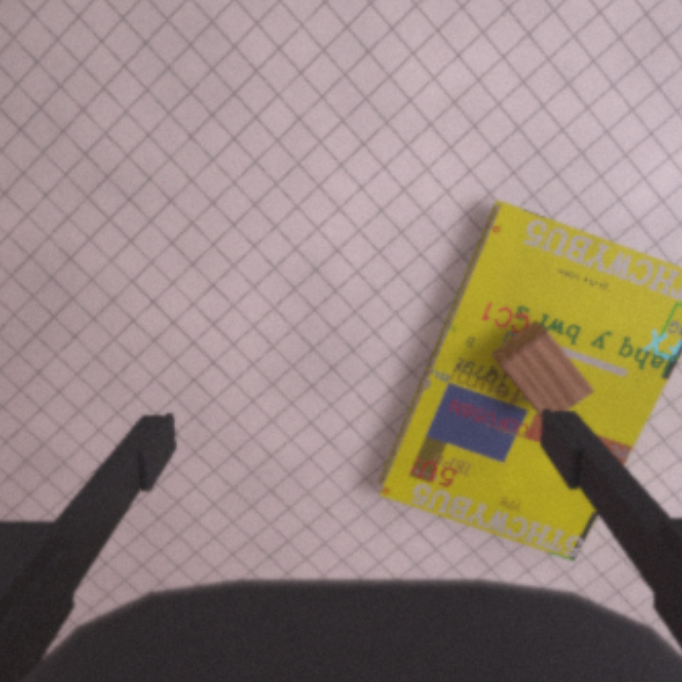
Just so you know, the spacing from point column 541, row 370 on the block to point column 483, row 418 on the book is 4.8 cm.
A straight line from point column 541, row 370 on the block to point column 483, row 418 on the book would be 4.8 cm long.
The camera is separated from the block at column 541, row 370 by 30.1 cm.
